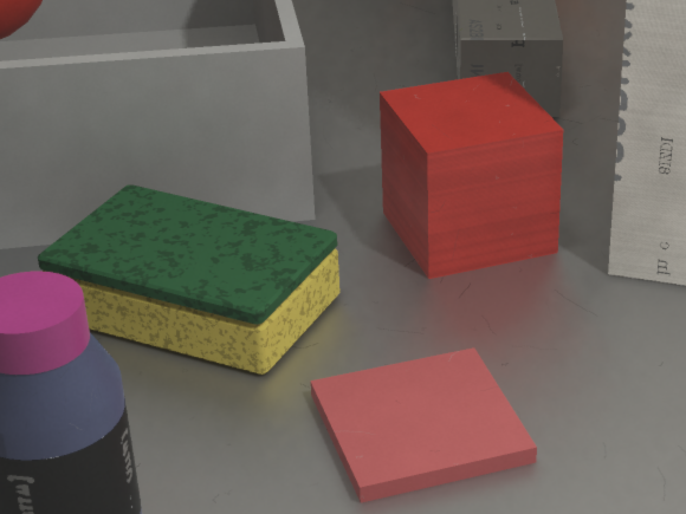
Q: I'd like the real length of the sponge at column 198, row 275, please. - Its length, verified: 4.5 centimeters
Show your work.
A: Actual size = 4.5 cm (as stated)
There's nothing to calculate: the length is 4.5 cm.
